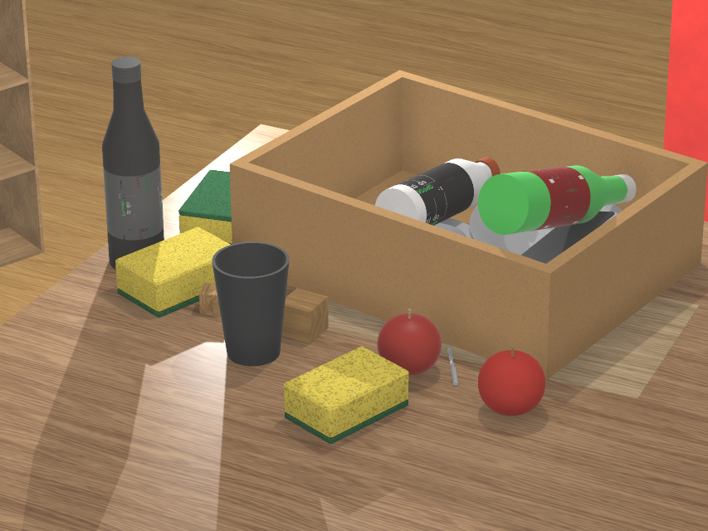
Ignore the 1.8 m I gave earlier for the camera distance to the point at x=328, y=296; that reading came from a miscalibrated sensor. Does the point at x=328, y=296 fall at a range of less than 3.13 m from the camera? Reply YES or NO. YES
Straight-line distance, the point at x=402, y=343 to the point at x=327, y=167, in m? 0.36 m
